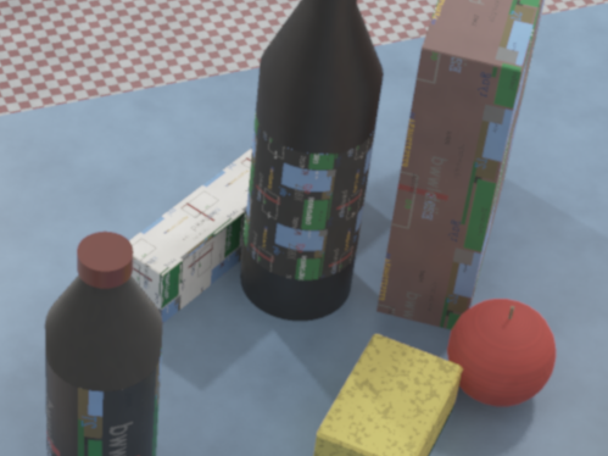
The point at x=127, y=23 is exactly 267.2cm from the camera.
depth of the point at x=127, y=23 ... 267.2cm
